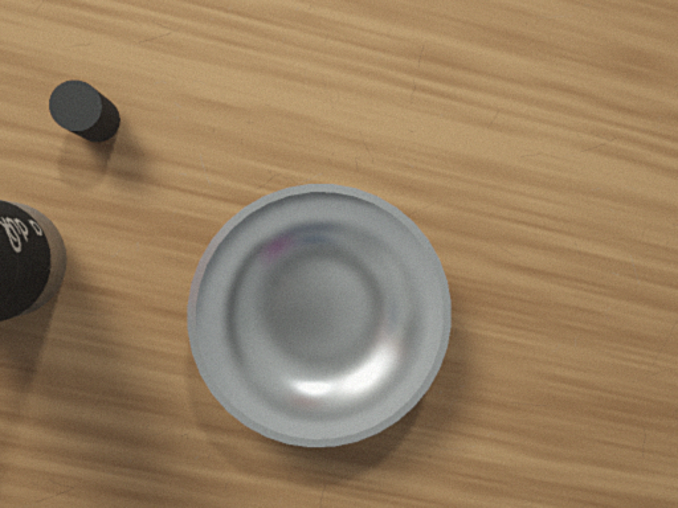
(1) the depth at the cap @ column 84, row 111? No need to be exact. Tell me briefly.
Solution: 20 centimetres.
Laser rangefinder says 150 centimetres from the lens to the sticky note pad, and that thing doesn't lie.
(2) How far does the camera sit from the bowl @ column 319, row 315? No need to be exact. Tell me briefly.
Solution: Approximately 23 centimetres.
